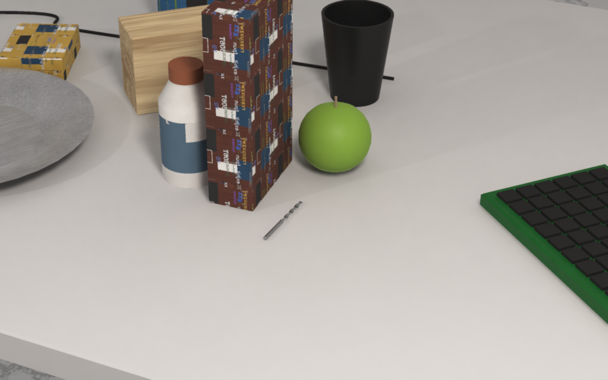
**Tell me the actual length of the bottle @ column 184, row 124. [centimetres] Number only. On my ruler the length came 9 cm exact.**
9

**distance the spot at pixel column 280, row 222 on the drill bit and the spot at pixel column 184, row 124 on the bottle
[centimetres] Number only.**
9.3

